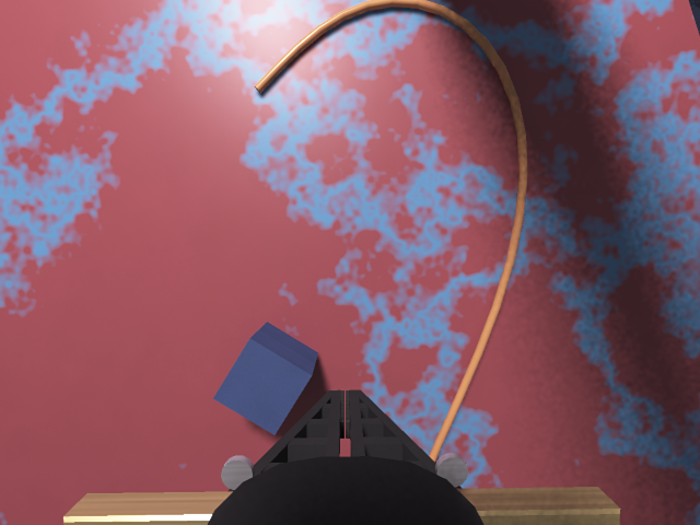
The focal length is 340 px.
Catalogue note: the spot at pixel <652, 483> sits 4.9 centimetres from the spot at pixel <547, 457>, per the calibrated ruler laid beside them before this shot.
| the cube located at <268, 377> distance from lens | 12.4 centimetres. |
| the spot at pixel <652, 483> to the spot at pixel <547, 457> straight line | 4.9 centimetres. |
